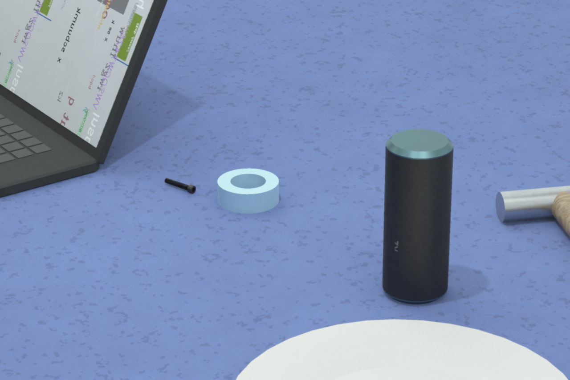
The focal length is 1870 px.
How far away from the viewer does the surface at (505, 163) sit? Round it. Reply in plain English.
The distance between the lens and the surface at (505, 163) is 1.7 m.
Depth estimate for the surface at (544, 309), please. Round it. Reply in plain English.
Seen from the camera, the surface at (544, 309) lies at a depth of 1.5 m.
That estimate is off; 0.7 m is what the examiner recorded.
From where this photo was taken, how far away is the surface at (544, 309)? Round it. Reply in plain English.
The distance from the camera to the surface at (544, 309) is 0.7 m.
